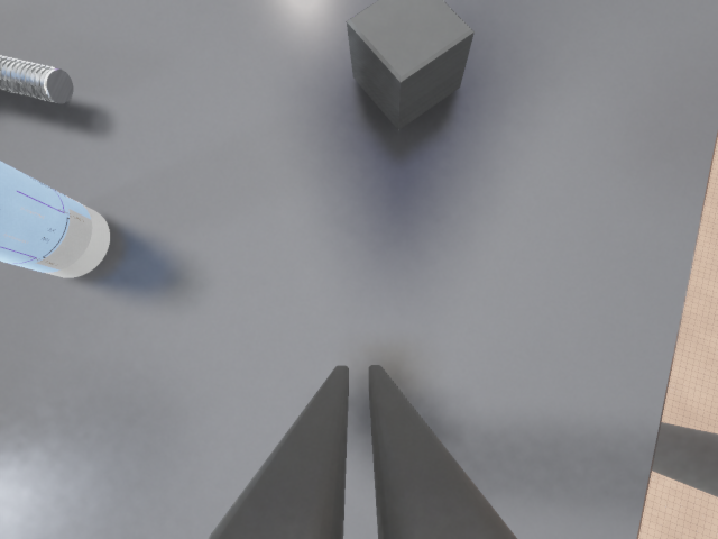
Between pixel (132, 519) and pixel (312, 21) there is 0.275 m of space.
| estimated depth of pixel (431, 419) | 0.191 m |
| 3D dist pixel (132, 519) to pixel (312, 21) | 0.275 m |
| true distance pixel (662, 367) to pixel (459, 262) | 0.102 m |
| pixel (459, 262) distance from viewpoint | 0.207 m |
